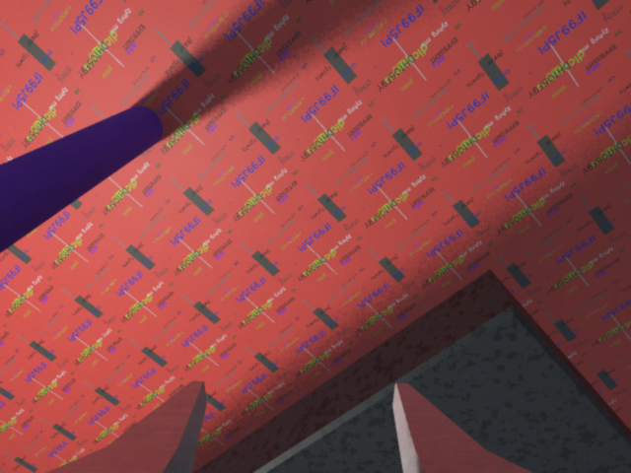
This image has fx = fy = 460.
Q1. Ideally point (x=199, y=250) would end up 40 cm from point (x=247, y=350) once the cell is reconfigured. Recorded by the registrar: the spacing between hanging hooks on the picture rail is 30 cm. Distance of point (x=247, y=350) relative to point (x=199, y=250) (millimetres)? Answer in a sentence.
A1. The direct distance between point (x=199, y=250) and point (x=247, y=350) works out to 321 millimetres.

